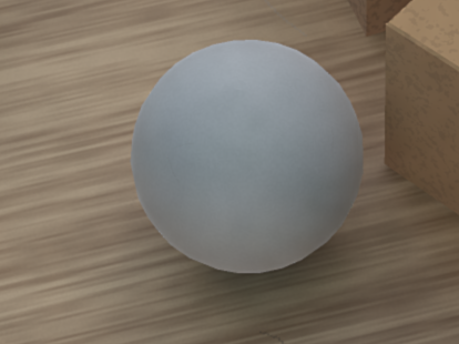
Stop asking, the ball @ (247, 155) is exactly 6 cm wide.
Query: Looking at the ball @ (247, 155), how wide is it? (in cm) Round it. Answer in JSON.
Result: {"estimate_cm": 6}
